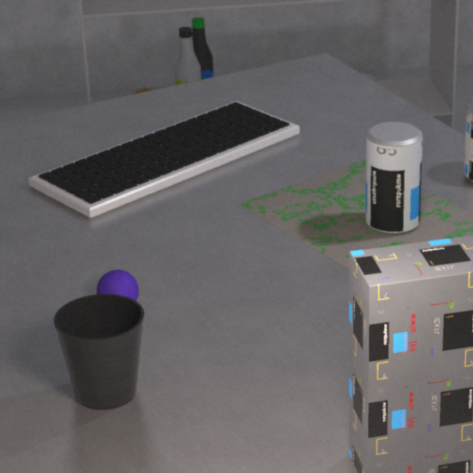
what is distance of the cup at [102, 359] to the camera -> I'd estimate 138 centimeters.
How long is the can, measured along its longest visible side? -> 13 centimeters or so.
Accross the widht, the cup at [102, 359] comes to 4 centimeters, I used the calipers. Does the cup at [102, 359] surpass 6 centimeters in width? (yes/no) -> No.
